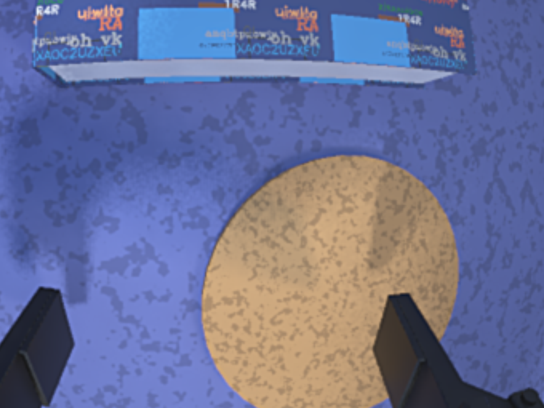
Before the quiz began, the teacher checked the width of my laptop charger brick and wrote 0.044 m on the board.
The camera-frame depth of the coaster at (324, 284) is 0.144 m.
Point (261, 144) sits 0.138 m from the camera.
